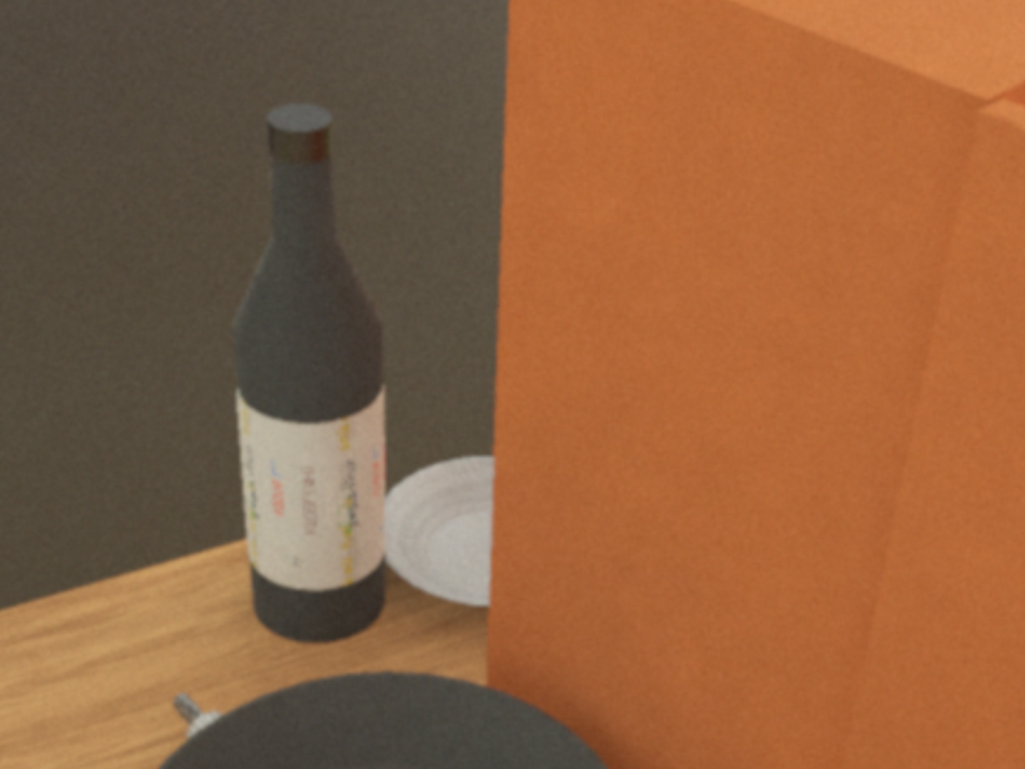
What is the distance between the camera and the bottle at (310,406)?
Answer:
Approximately 902 mm.
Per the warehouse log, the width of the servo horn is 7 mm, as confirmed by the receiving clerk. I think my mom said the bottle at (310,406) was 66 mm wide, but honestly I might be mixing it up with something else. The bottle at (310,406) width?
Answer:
72 mm
